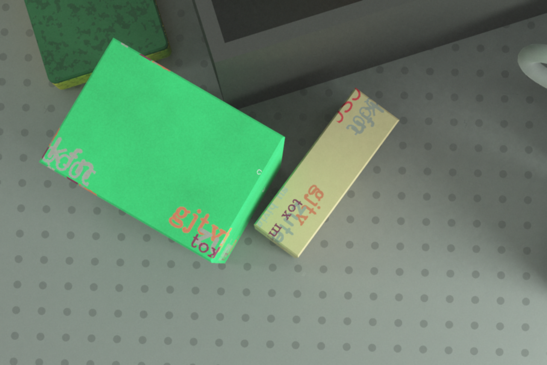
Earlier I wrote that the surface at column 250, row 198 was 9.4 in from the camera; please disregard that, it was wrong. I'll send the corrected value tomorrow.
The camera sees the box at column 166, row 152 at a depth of 20.5 in.
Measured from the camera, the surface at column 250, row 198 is 21.1 in away.
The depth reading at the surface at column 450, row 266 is 26.9 in.
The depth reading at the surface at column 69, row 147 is 20.5 in.
